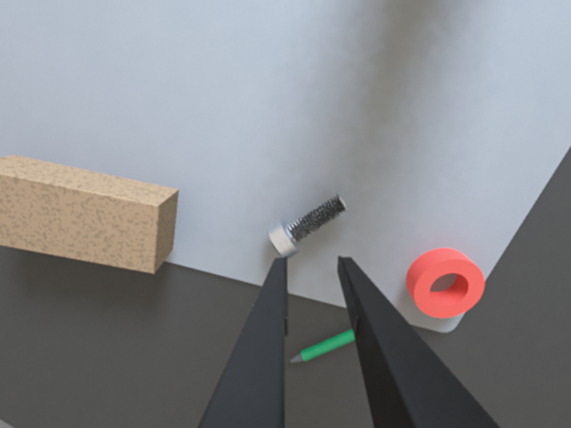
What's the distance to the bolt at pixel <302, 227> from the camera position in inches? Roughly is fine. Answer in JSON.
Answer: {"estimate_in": 9}
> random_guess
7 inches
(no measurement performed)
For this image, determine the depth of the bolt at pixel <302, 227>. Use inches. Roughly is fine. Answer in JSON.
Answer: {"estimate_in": 9}
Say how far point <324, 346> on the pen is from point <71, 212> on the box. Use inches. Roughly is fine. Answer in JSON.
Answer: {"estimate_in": 9}
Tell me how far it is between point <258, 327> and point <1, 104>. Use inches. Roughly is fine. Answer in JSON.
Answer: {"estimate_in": 10}
